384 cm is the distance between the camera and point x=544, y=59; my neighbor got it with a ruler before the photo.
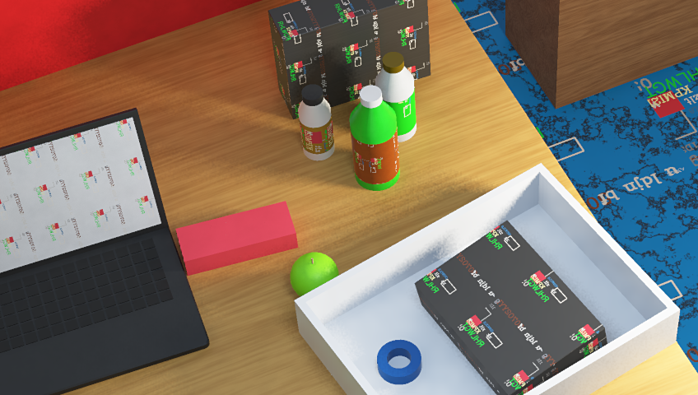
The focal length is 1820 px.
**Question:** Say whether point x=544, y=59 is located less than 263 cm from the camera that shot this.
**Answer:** Nope

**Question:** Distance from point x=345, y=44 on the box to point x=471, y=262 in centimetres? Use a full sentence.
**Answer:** A straight line from point x=345, y=44 on the box to point x=471, y=262 would be 41 cm long.

